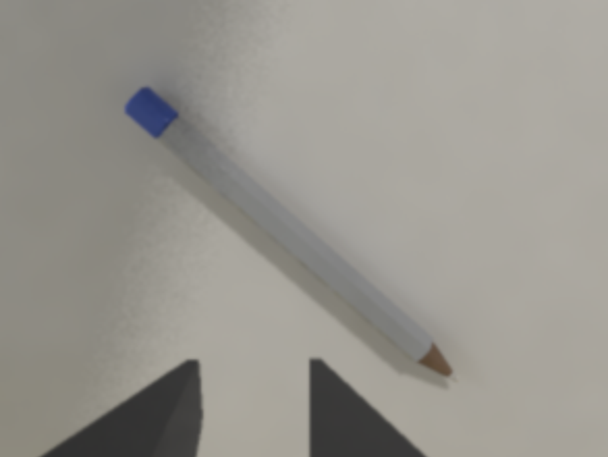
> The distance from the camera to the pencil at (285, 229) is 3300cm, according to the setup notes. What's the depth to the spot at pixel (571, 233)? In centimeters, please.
Around 19cm
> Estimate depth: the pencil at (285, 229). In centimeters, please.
I think there's been a mix-up: it looks like 18cm, not 3300cm.
